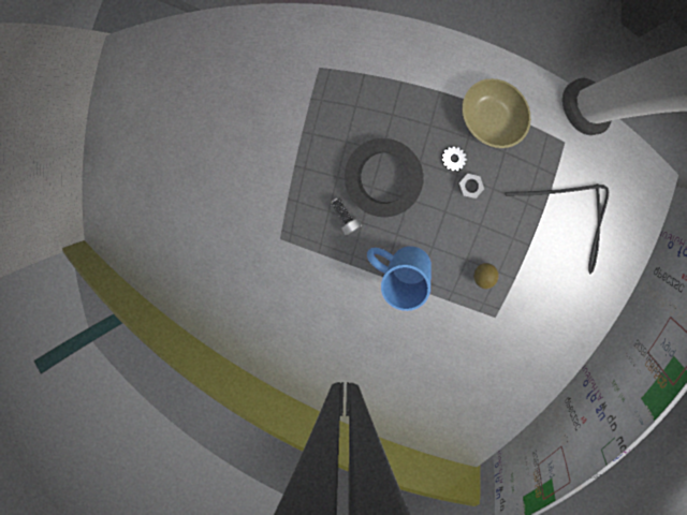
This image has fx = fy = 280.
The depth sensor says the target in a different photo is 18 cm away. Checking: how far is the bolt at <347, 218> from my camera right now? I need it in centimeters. roughly 42 cm
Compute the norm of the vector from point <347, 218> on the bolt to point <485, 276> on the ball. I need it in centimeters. roughly 23 cm
